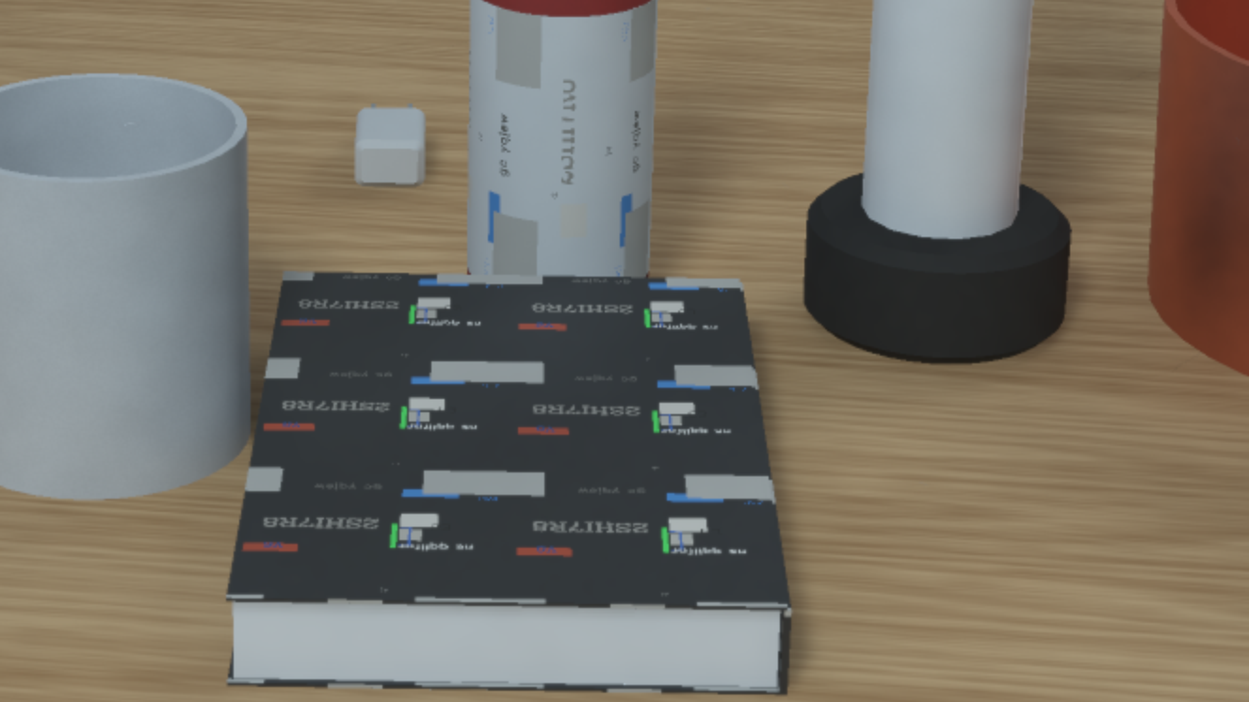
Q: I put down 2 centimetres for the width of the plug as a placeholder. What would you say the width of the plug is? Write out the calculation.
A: Depth ≈ 109.9 cm
Edges: (356, 144), (424, 144)
Span in pixels = 424 - 356 = 68 px
Focal length ≈ 3320 px
Physical span = depth × span in pixels / focal length = 109.9 × 68 / 3320 = 2.3 cm
